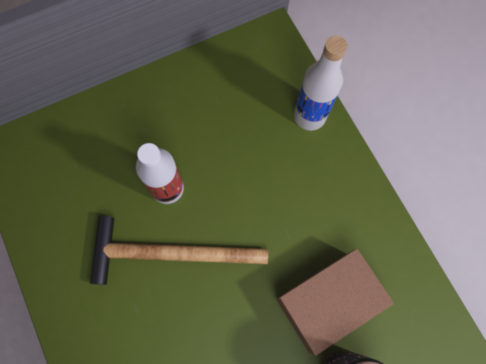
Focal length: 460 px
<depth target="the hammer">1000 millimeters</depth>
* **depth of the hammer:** 1000 millimeters
